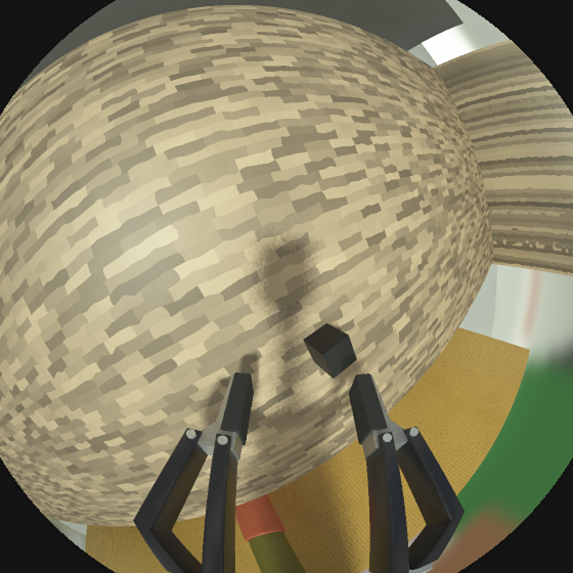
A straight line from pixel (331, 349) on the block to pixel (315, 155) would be 147 millimetres long.
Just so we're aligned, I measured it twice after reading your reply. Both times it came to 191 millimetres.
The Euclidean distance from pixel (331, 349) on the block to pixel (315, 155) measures 191 millimetres.
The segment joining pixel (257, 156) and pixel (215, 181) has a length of 46 millimetres.
